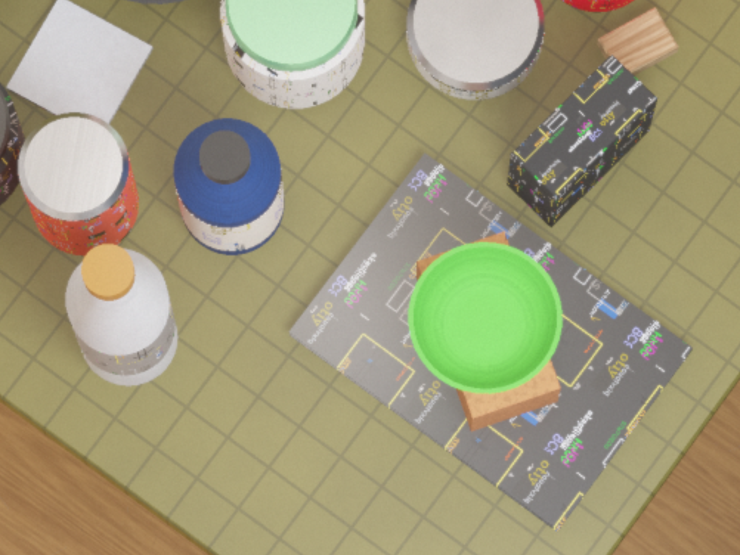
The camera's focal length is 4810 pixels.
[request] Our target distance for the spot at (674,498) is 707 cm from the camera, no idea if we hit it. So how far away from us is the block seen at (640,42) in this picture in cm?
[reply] roughly 297 cm
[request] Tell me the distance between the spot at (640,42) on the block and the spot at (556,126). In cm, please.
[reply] roughly 12 cm
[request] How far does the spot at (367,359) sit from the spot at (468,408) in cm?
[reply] roughly 9 cm
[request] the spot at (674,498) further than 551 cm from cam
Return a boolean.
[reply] false
